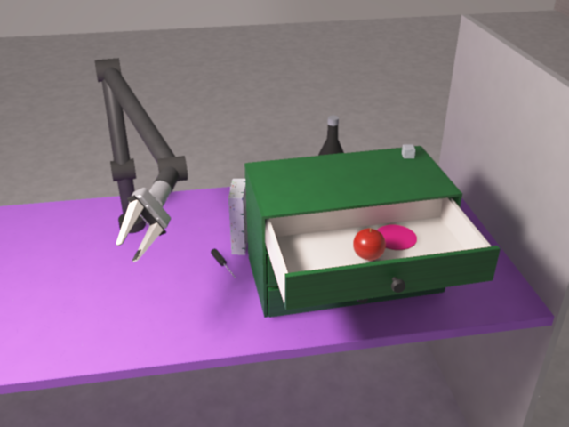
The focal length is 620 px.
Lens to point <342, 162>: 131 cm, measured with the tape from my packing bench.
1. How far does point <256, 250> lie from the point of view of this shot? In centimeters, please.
127
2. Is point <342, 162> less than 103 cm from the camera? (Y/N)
N
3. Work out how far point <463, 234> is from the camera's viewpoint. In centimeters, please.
118
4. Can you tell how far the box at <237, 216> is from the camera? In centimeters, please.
139
